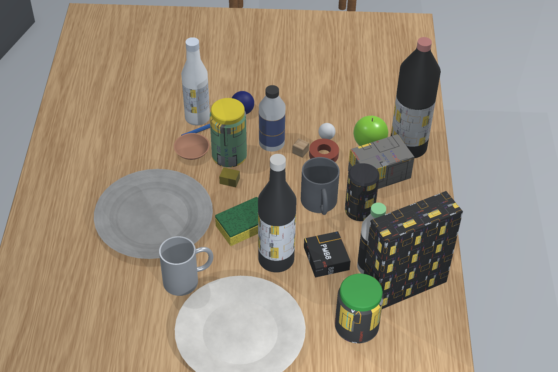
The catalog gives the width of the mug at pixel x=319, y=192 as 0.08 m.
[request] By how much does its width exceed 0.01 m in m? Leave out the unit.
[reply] 0.07
